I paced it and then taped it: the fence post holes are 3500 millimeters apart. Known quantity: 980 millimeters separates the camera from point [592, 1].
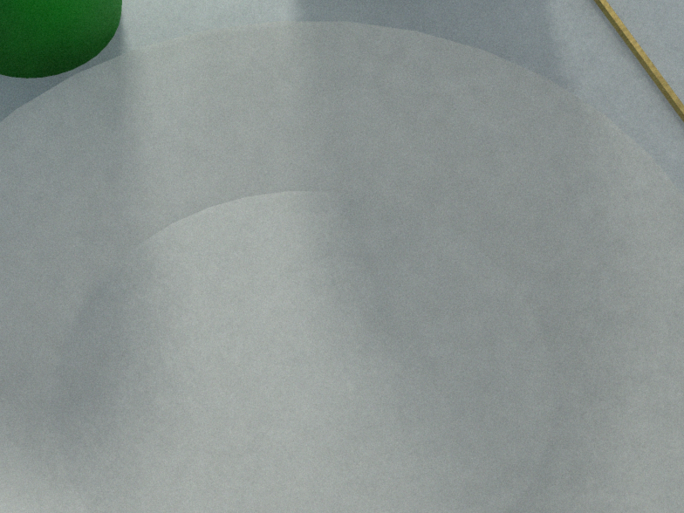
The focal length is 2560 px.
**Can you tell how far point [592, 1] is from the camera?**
980 millimeters

